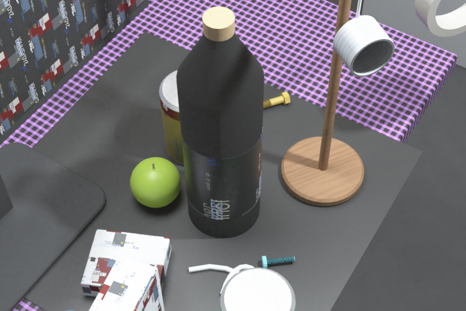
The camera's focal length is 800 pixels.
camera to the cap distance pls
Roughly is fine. 0.63 m
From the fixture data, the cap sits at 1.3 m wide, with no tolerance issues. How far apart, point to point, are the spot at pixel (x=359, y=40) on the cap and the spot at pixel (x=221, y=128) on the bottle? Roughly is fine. 0.21 m
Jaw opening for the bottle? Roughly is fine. 0.08 m
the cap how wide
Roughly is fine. 1.3 m can't be right. It looks like about 0.04 m.
